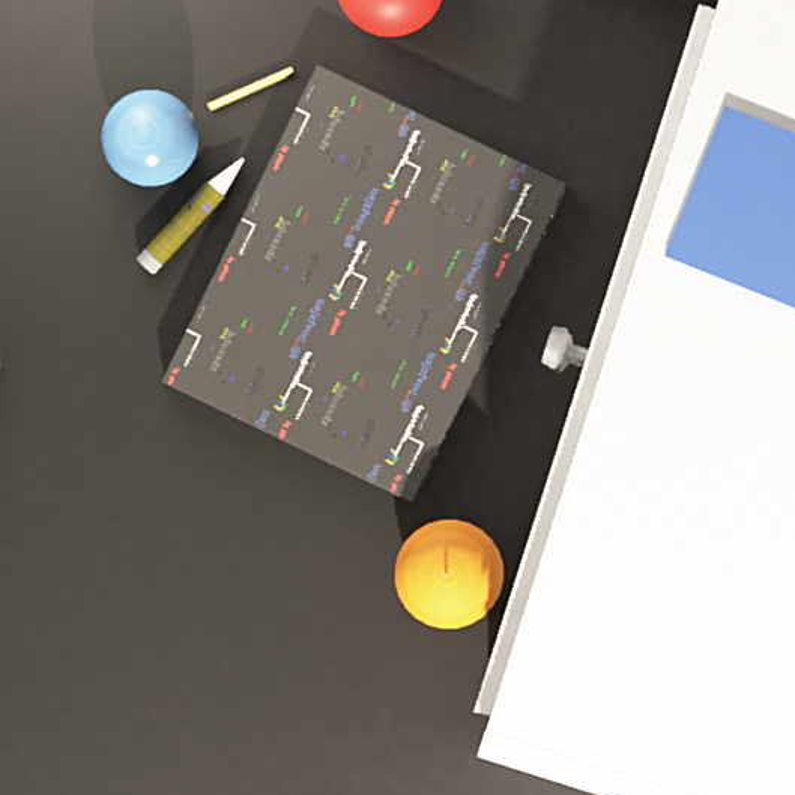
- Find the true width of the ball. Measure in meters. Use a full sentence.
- The true width of the ball is 0.06 m.
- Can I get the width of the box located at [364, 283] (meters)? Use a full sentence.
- Width-wise, the box located at [364, 283] comes in at 0.19 m.
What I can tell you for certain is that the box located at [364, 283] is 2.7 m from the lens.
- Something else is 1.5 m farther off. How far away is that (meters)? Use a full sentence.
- Going by the figure you gave, it's 4.2 m.
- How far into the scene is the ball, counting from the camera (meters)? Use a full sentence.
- Measured from the camera, the ball is 2.66 m away.
